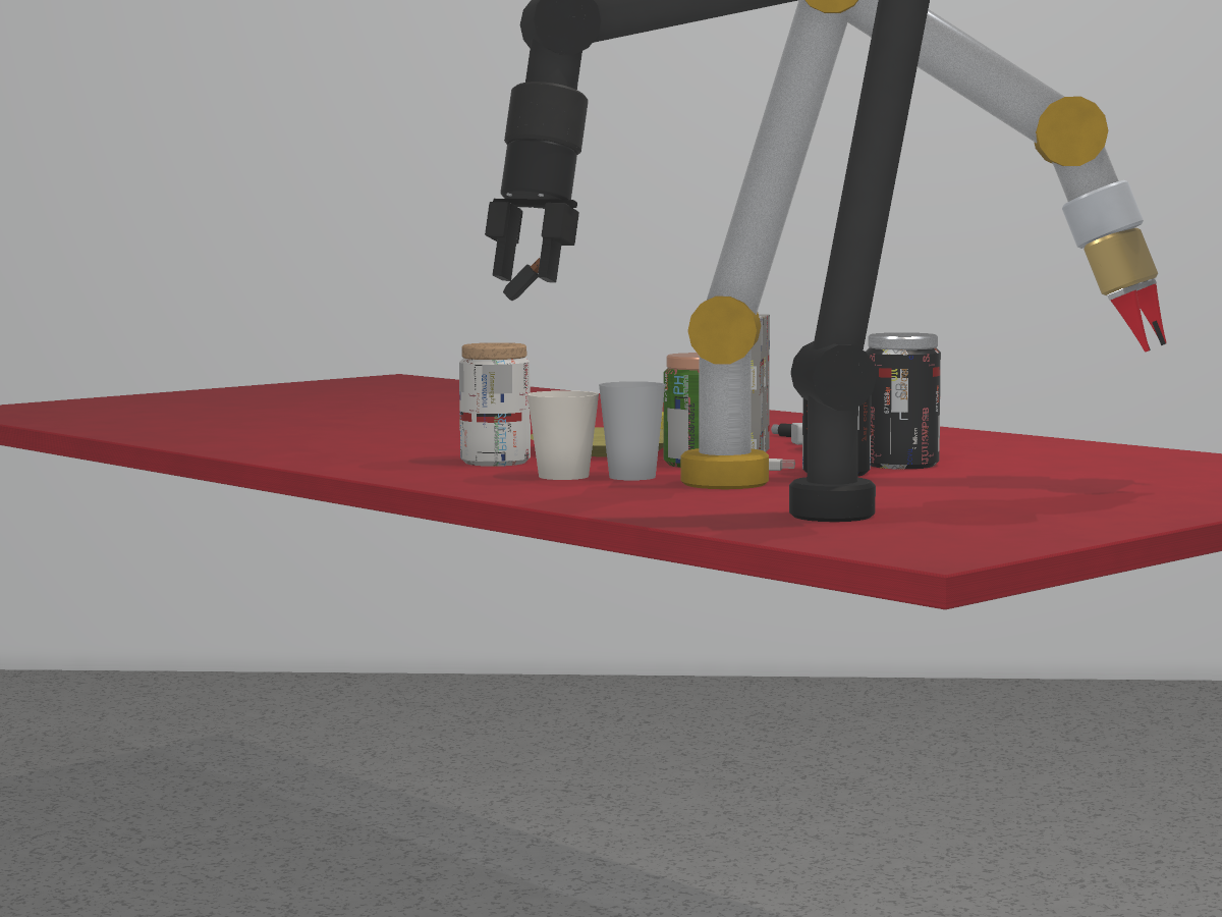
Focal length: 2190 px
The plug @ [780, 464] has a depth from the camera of 2.5 metres.
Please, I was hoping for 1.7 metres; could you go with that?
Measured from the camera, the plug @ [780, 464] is 2.5 metres away.
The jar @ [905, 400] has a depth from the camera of 2.5 metres.
